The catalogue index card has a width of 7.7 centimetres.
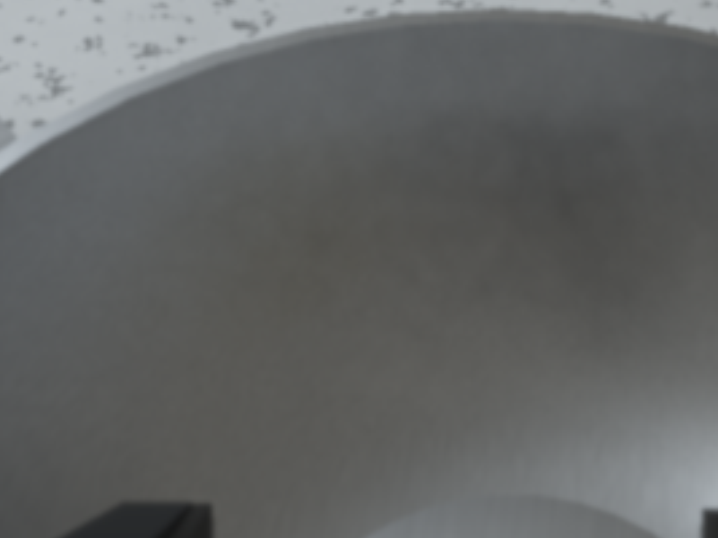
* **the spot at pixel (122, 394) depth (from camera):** 20.5 centimetres.
